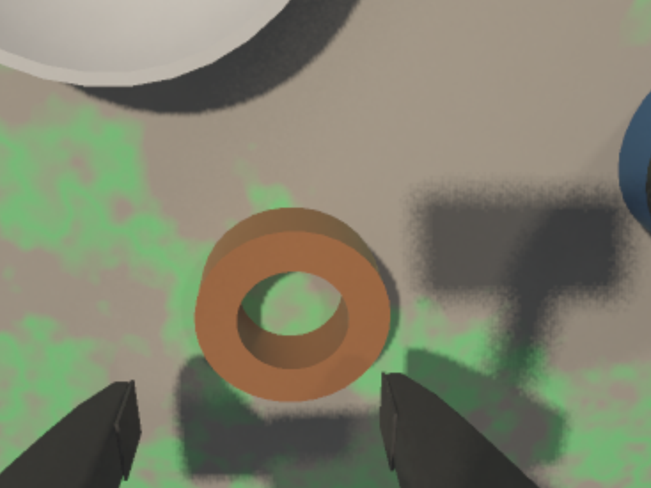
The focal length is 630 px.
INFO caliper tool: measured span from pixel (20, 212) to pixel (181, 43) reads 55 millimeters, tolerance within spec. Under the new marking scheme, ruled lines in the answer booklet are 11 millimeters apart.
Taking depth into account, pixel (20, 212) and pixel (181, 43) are 55 millimeters apart.
